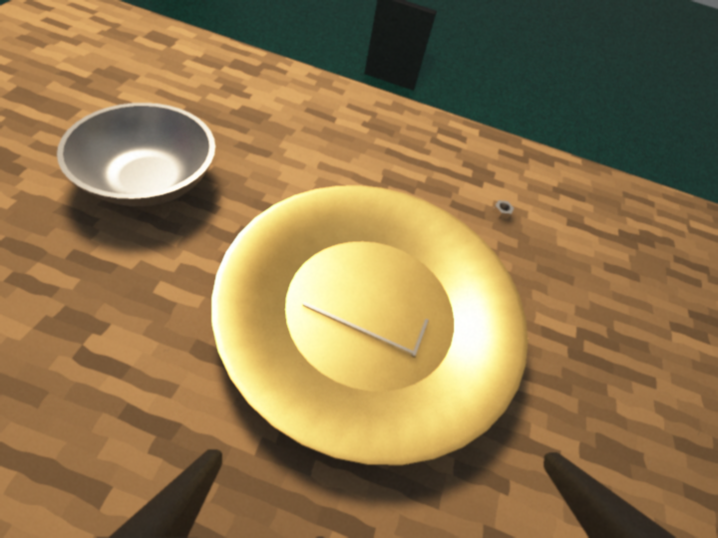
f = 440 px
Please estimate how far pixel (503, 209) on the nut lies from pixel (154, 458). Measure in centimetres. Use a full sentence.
The vector from pixel (503, 209) on the nut to pixel (154, 458) has a length of 27.8 cm.
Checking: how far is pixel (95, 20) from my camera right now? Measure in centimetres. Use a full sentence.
The camera depth at pixel (95, 20) is 39.6 cm.
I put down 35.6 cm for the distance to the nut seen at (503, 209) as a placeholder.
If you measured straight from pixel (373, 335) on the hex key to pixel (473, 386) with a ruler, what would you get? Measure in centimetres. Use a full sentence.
Between pixel (373, 335) on the hex key and pixel (473, 386), the distance is 6 cm.
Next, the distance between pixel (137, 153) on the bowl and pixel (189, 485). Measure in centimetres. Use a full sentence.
The segment joining pixel (137, 153) on the bowl and pixel (189, 485) has a length of 25.2 cm.
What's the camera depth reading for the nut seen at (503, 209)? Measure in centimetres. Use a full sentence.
The depth of the nut seen at (503, 209) is 33.4 cm.
